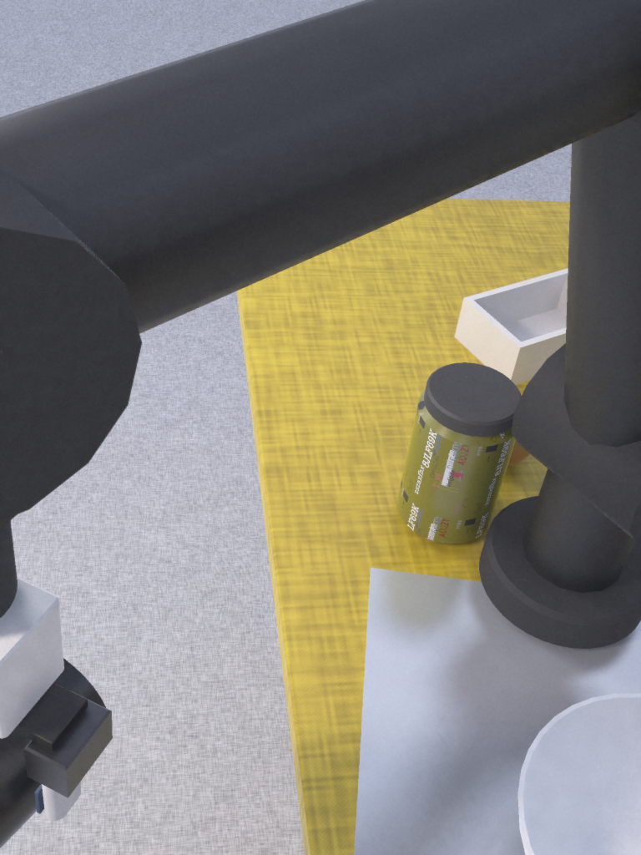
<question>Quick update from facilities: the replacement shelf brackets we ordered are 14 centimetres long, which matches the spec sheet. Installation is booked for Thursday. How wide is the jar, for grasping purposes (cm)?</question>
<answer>7.6 centimetres</answer>
